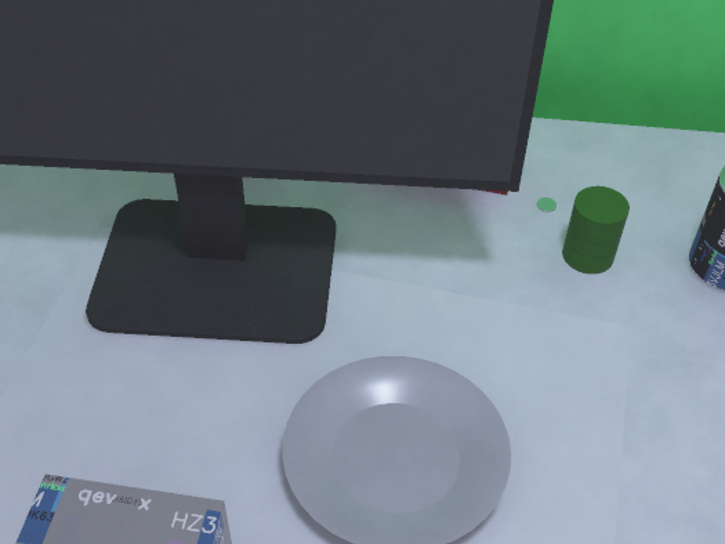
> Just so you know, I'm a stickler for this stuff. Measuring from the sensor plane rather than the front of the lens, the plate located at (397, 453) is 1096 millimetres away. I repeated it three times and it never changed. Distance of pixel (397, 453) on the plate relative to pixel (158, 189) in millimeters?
552 millimetres
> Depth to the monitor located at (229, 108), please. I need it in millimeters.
1081 millimetres
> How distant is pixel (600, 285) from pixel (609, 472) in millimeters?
287 millimetres
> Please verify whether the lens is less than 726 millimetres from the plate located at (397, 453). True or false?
False
